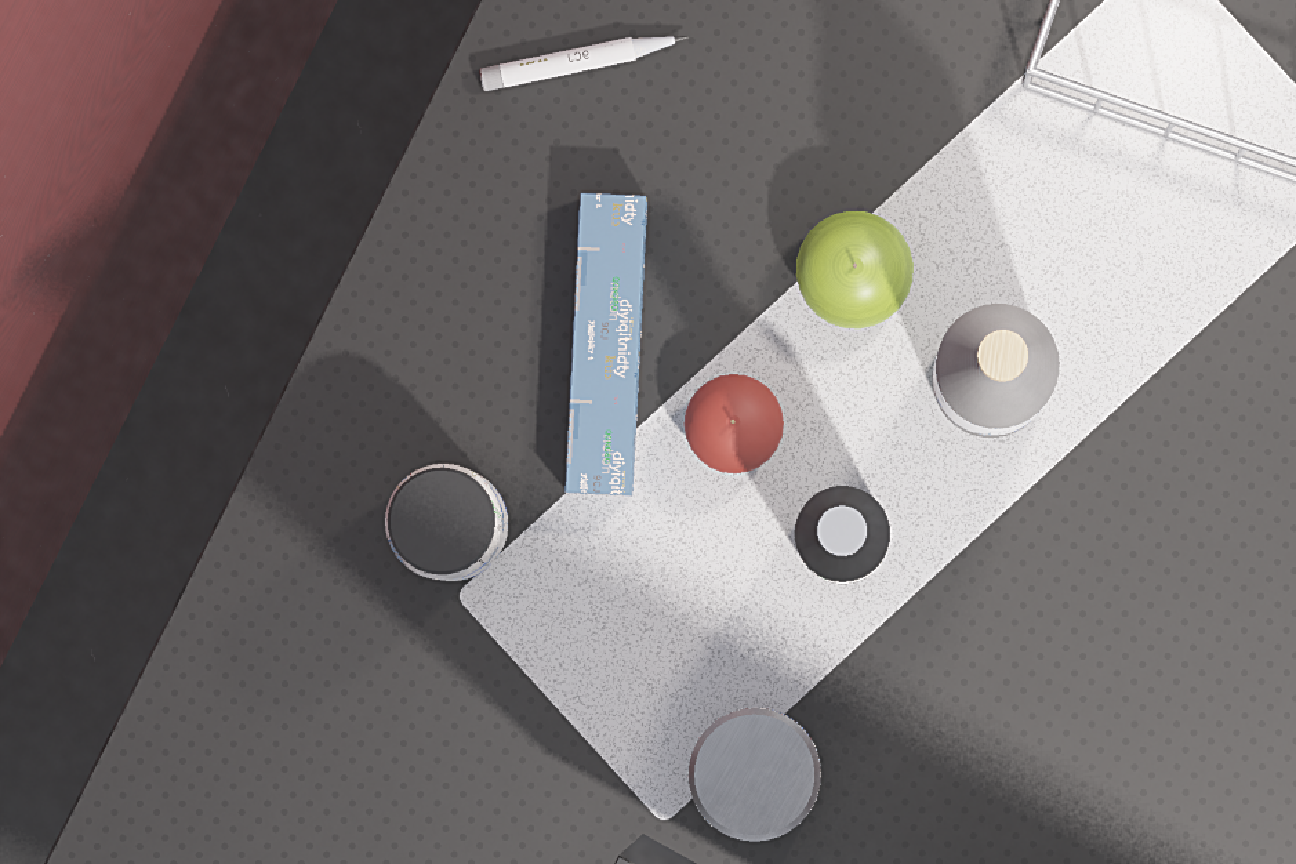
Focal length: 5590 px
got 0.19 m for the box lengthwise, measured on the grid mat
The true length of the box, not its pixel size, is 0.19 m.
